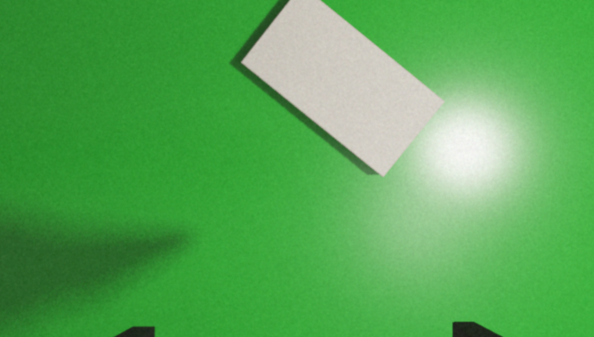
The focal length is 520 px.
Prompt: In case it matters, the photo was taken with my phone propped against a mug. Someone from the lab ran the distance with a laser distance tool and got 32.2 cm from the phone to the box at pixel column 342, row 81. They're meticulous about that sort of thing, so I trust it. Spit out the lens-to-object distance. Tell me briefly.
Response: I'll go with the given 32.2 cm.

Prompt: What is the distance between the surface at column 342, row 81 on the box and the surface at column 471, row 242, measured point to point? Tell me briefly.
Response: Straight line: 13.8 cm.

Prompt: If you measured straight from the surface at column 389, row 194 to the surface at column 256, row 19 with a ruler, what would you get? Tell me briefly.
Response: Straight line: 14.6 cm.

